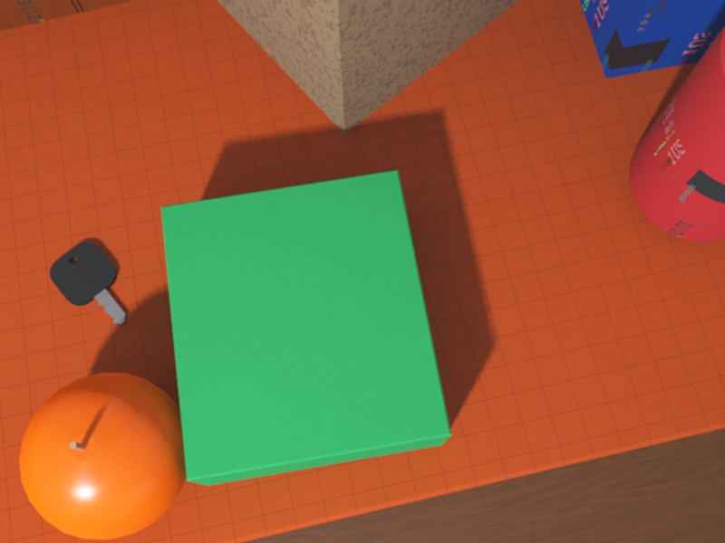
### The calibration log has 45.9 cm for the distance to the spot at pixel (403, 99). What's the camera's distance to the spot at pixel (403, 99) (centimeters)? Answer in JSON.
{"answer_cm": 45.9}

